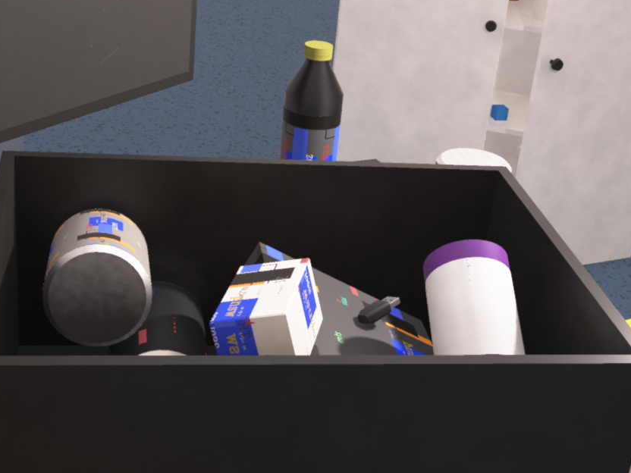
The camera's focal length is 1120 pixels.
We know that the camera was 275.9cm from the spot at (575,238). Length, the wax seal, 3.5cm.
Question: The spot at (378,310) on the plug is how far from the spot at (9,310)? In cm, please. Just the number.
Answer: 27.1

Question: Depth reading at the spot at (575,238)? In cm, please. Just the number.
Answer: 275.9

